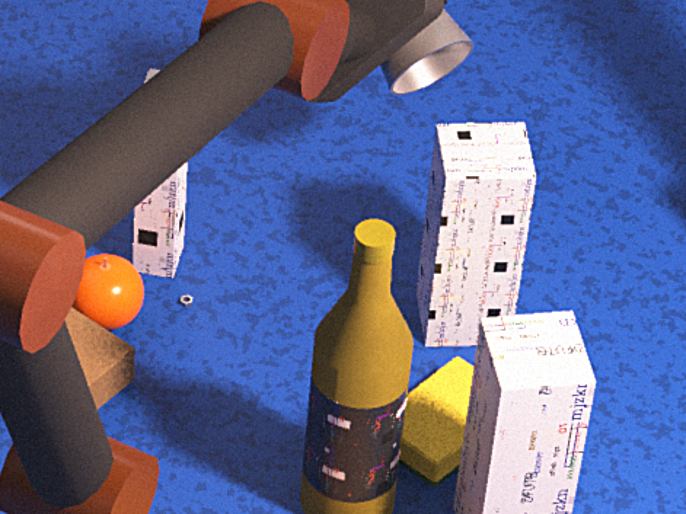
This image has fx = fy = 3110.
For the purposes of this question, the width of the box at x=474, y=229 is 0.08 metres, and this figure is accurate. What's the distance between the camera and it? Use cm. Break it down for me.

Actual span ~ 8.0 cm (your figure)
Edges: (425, 228), (524, 240)
Span in pixels = sqrt((524 - 425)**2 + (240 - 228)**2) = 100 px
Distance from the camera = focal length * actual span / span in pixels = 3110 * 8.0 / 100 = 248.8 cm
